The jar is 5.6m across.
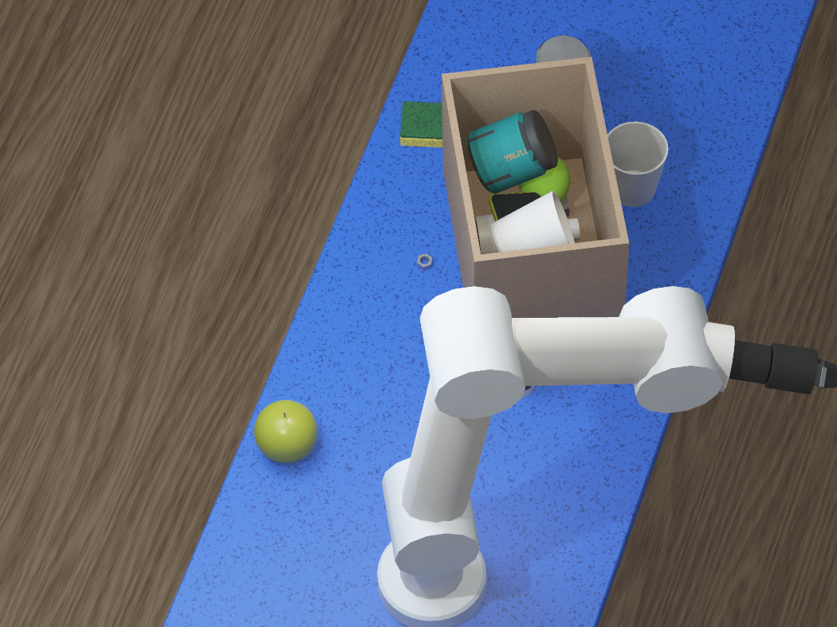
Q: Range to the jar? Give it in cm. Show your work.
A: 5.6m can't be right, so I'll go by the picture.
Physical size ≈ 11.1 cm
Edge pixels: (473, 166), (550, 135)
Size in pixels = √((550 − 473)² + (166 − 135)²) = 83 px
Focal length ≈ 3670 px
Distance from the camera = focal length × physical size ÷ size in pixels = 3670 × 11.1 ÷ 83 = 490.8 cm
